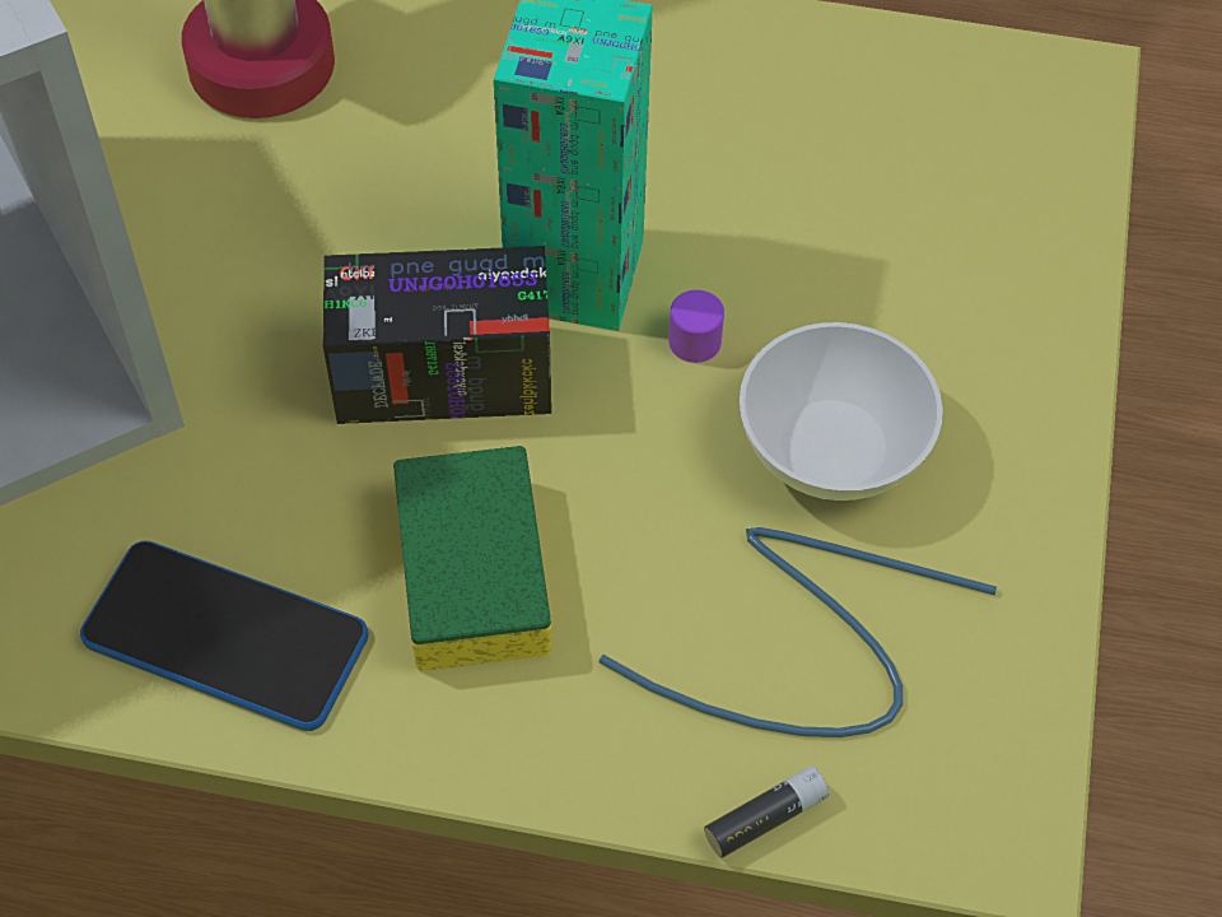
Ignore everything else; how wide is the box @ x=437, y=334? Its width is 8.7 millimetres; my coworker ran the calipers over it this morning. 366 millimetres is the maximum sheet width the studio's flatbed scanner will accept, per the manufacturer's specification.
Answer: About 124 millimetres, going by the photo. Is 8.7 millimetres a typo?
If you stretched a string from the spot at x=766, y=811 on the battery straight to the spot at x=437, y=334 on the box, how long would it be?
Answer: I get 313 millimetres.
